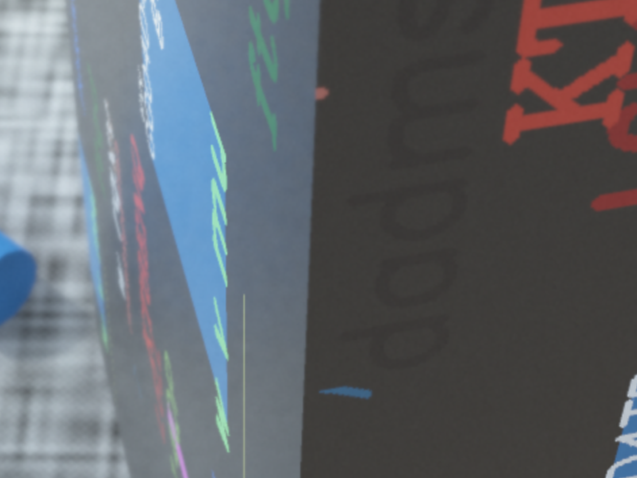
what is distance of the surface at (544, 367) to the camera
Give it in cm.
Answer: The surface at (544, 367) sits about 17.2 cm away.
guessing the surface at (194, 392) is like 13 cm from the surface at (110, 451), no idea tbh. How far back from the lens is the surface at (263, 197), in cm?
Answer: Its depth is about 16.9 cm.
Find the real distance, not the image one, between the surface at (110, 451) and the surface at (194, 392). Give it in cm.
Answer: Just about 18.2 cm.
